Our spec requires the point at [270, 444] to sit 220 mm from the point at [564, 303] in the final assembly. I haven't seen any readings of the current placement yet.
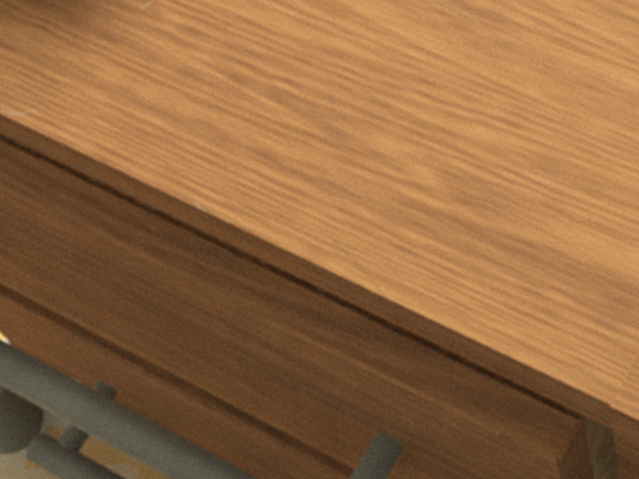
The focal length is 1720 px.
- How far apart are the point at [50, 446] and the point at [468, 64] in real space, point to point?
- 249 mm.
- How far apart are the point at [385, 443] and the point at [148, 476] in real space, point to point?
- 239 mm.
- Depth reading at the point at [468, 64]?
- 399 mm.
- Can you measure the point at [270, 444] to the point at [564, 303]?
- 178 mm.
